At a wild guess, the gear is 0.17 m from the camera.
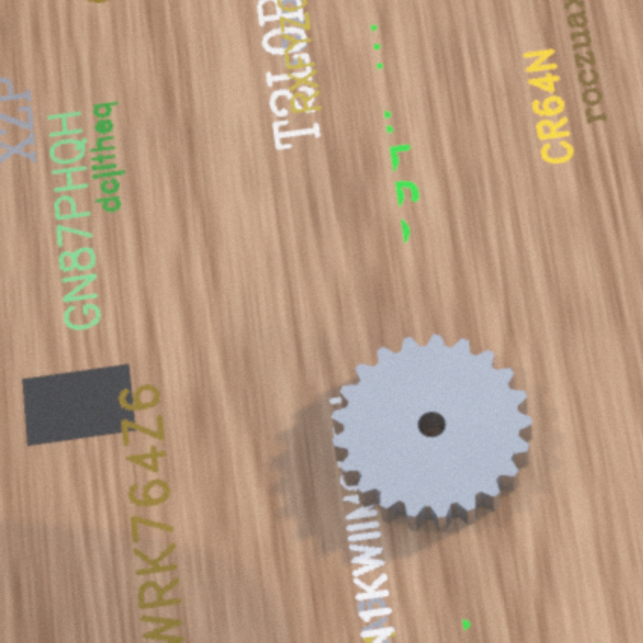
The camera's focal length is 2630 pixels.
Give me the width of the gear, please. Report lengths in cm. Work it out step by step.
Depth ≈ 69.6 cm
Edges: (335, 433), (530, 433)
Apparent size = 530 - 335 = 195 px
Actual size = depth · apparent size / focal length = 69.6 · 195 / 2630 = 5.2 cm
